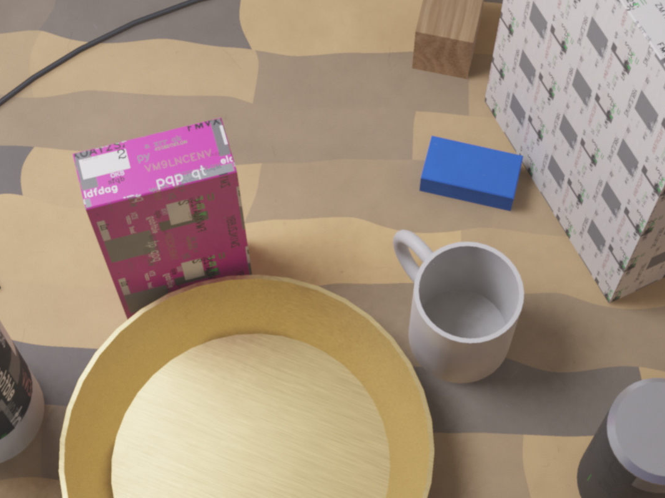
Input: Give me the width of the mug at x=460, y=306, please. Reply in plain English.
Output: Close to 7.4 centimeters.
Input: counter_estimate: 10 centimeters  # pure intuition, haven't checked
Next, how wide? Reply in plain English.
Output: Just about 7.4 centimeters.
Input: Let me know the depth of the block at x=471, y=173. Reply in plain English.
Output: Looks like 98.4 centimeters.
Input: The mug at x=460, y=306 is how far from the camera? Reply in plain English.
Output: Approximately 95.9 centimeters.
